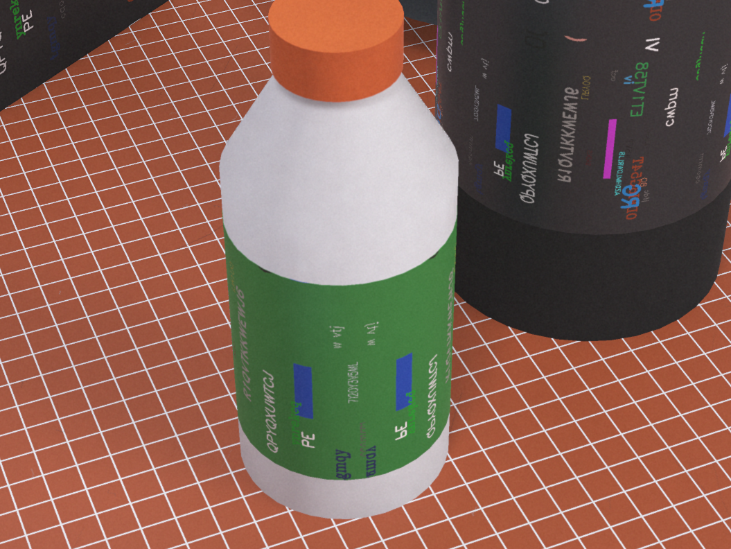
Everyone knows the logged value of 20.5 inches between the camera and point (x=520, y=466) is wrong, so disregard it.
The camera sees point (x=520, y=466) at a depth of 18.6 inches.
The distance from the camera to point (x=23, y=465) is 18.6 inches.
